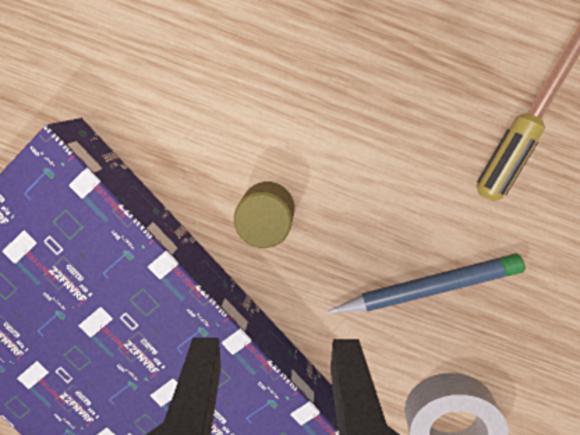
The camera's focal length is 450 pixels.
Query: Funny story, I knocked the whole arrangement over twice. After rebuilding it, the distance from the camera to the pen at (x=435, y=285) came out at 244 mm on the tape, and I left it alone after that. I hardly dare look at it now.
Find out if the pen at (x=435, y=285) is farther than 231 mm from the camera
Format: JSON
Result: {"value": true}
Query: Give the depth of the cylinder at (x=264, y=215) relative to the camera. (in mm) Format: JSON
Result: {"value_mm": 223}
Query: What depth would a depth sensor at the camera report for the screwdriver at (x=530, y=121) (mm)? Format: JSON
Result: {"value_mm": 211}
